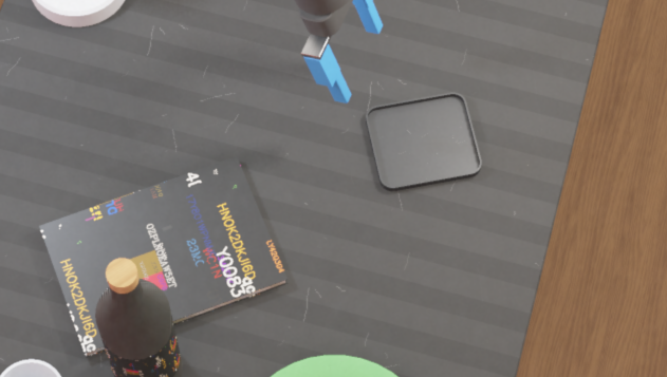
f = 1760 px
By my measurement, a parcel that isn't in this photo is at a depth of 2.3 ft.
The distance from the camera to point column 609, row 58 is 9.6 ft.
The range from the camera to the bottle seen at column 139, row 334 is 5.8 ft.
